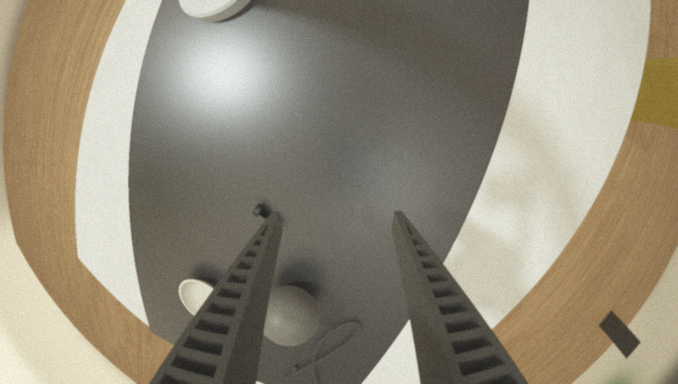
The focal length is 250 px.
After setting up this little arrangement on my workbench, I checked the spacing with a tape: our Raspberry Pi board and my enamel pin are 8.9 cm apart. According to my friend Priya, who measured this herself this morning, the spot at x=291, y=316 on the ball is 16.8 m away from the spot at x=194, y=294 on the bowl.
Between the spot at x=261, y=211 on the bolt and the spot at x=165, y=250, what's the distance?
16.8 cm
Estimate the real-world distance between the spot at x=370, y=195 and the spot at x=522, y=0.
27.5 cm
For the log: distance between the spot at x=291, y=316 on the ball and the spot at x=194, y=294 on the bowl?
That 16.8 m doesn't fit this picture. I'd estimate 16.8 cm.
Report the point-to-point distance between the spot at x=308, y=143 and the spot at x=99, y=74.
32.5 cm
